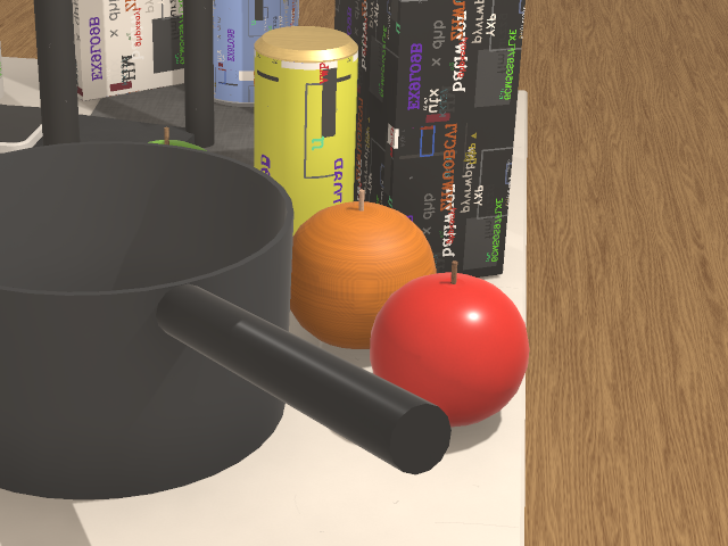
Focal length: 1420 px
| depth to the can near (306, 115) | 71 cm |
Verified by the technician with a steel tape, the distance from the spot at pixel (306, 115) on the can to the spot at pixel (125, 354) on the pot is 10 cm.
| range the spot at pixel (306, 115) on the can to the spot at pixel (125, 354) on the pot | 10 cm |
